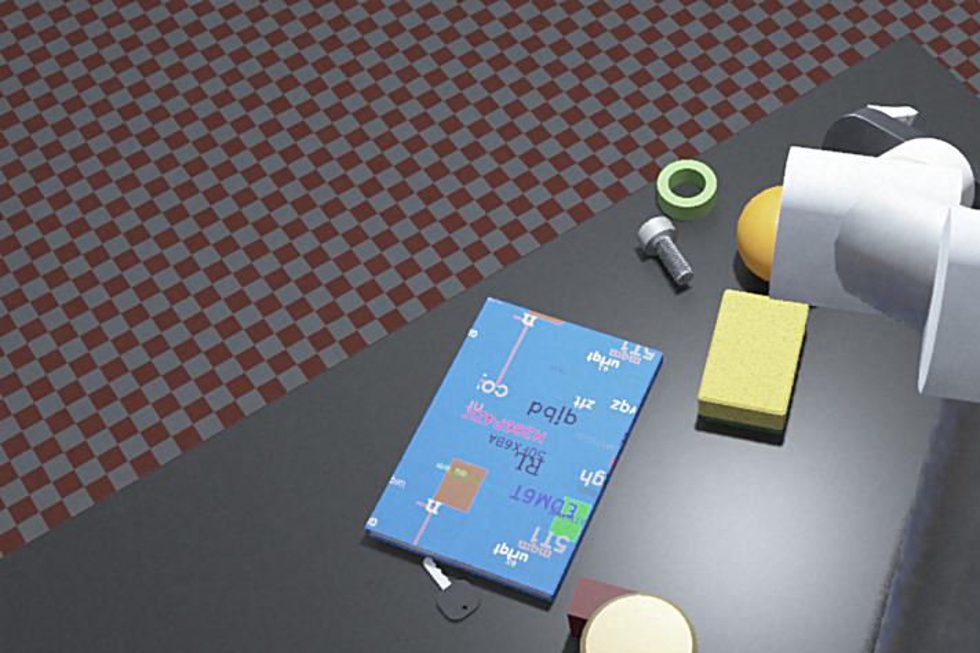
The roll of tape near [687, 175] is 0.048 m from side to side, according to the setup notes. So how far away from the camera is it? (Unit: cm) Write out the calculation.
True size = 4.8 cm (your figure)
Opposite edges: (658, 190), (716, 190)
Size in pixels = 716 - 658 = 58 px
Focal length ≈ 1450 px
Distance = focal length · true size / size in pixels = 1450 · 4.8 / 58 = 120.0 cm
